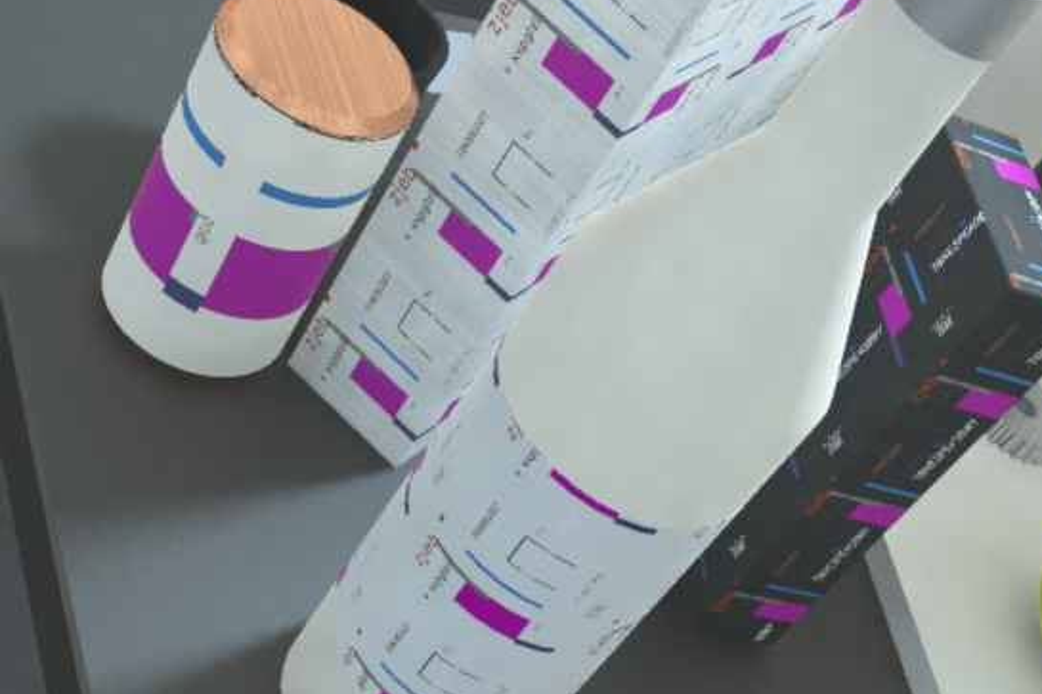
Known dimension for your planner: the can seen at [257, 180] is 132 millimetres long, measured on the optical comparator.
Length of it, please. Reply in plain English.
132 millimetres end to end.
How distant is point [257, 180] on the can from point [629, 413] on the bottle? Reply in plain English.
181 millimetres
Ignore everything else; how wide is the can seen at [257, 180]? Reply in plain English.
63 millimetres wide.
